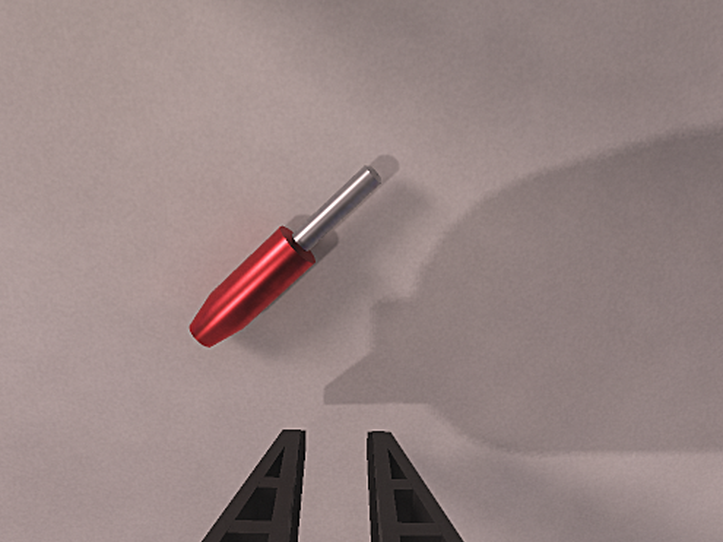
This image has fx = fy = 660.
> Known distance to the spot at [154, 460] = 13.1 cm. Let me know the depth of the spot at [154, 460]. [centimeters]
13.1 cm.
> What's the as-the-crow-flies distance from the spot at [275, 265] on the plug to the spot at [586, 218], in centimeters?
5.6 cm.
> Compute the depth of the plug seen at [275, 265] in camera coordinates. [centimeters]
10.9 cm.
